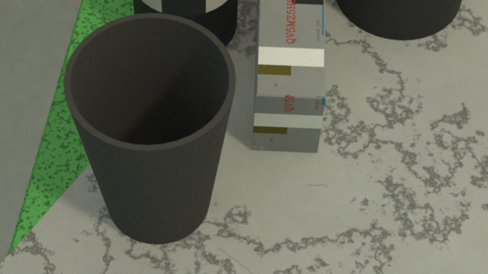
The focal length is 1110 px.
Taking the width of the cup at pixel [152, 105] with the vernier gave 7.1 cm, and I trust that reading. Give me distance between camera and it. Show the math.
Physical size ~ 7.1 cm (your figure)
Edges: (86, 153), (233, 97)
Size in pixels = sqrt((233 - 86)**2 + (153 - 97)**2) = 157 px
Distance = focal length * physical size / size in pixels = 1110 * 7.1 / 157 = 50.2 cm
